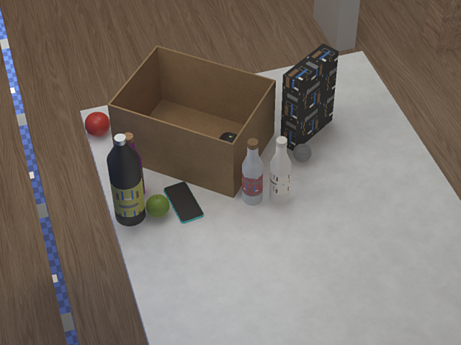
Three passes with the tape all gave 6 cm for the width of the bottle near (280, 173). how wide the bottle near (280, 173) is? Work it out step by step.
Physical size ≈ 6.0 cm, as given
Answer: 6.0 cm
